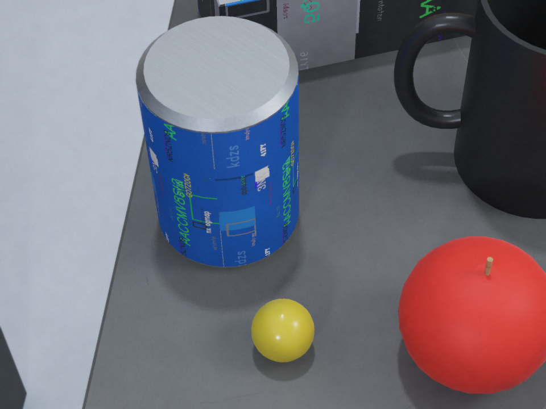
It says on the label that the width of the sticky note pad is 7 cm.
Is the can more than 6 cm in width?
yes
